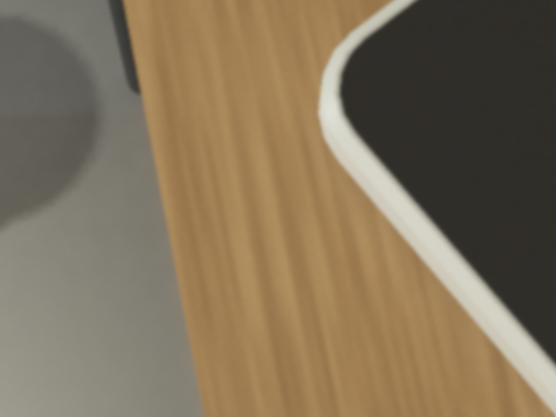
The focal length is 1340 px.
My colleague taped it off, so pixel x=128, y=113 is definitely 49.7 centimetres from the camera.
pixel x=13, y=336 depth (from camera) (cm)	47.3
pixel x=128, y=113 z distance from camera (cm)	49.7
